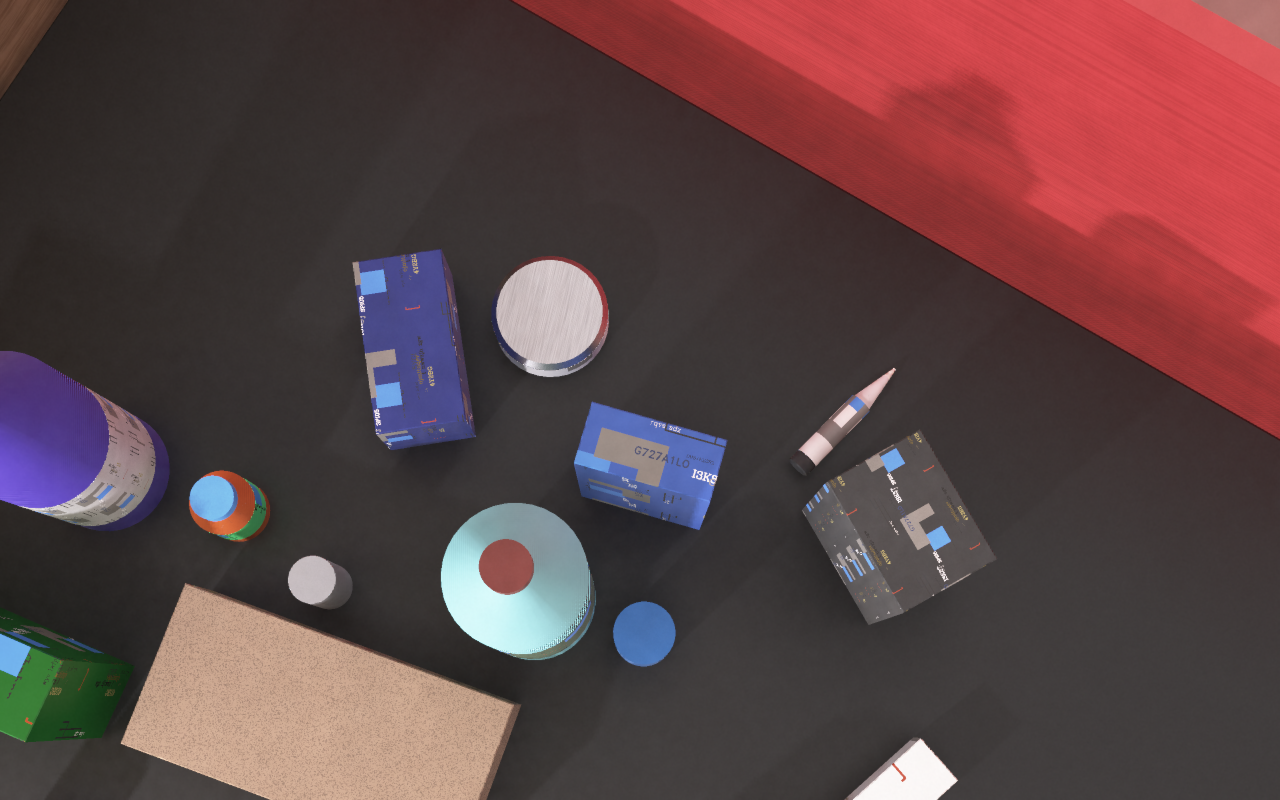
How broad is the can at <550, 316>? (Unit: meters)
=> 0.085 m.
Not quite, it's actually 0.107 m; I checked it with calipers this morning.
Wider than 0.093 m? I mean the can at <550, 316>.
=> Yes.
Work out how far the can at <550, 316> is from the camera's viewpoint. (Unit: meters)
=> 1.651 m.
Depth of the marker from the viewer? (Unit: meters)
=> 1.658 m.
